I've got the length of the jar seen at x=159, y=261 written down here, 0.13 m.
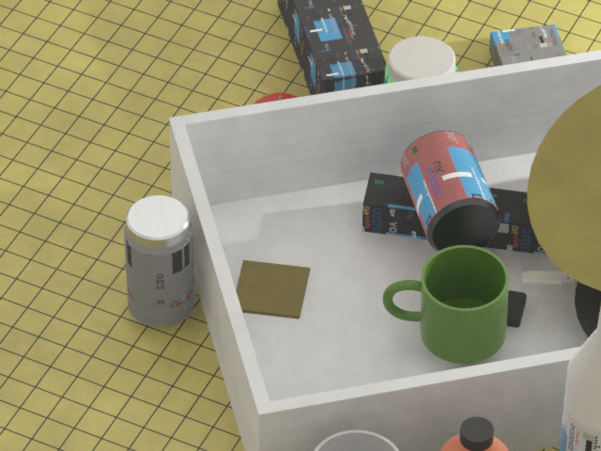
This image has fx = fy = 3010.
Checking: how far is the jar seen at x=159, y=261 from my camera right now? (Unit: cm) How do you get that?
Real size = 13.0 cm (from the question)
Edges: (157, 195), (161, 326)
Apparent size = sqrt((161 - 157)^2 + (326 - 195)^2) = 131 px
Distance from the camera = focal length * real size / apparent size = 3010 * 13.0 / 131 = 298.7 cm
